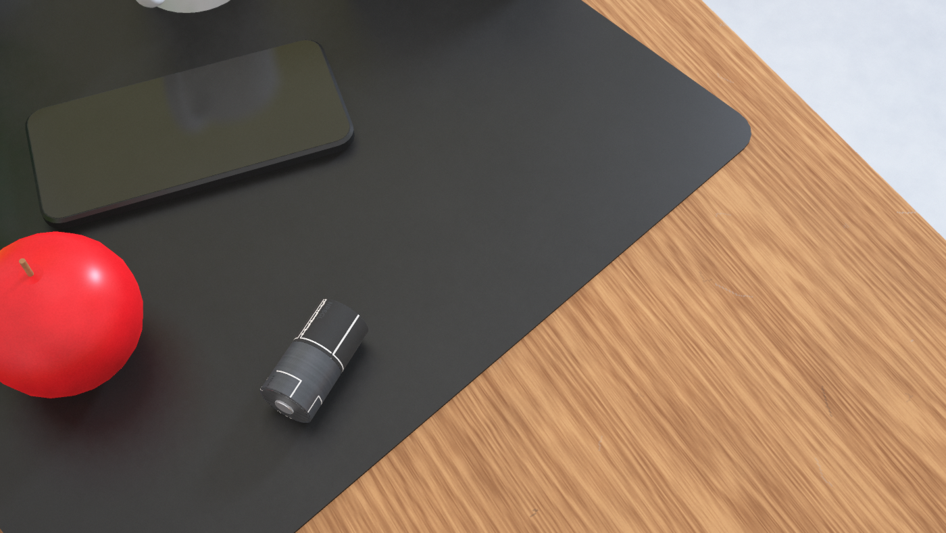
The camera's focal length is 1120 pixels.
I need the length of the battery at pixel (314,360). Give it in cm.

5.4 cm

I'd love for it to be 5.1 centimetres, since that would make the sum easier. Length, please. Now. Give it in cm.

5.4 cm

